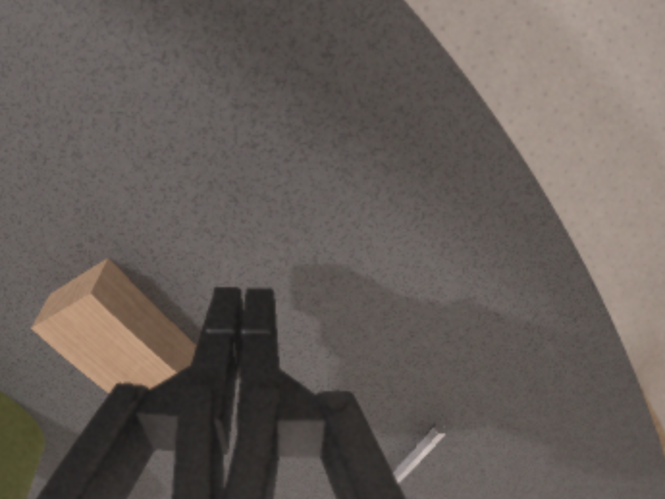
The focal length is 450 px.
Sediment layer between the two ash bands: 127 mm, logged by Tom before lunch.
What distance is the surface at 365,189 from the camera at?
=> 129 mm
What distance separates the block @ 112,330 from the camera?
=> 131 mm
